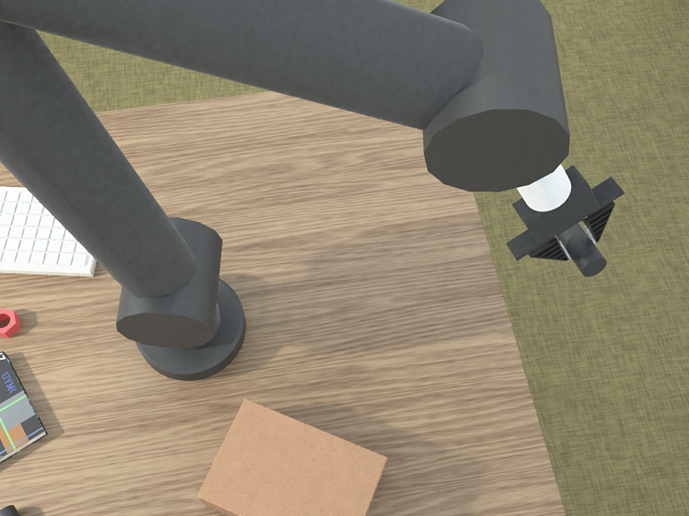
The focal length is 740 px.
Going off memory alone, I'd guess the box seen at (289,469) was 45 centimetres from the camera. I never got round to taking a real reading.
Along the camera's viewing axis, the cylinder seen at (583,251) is 74 centimetres out.
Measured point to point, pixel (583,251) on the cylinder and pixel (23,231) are 74 centimetres apart.
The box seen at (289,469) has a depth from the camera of 84 centimetres.
